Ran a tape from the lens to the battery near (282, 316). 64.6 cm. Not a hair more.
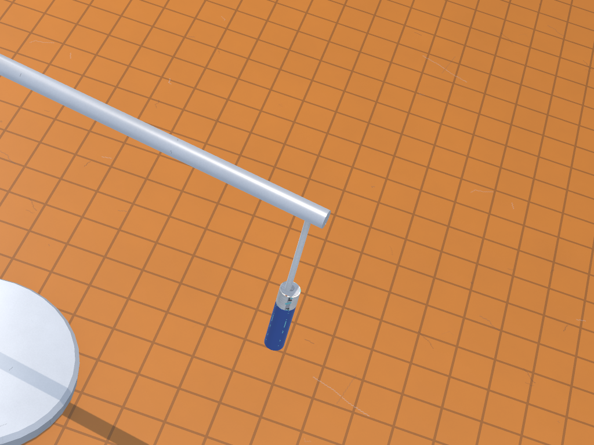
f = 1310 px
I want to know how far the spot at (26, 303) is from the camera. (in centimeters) 83.7
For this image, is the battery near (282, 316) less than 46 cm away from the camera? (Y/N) N.
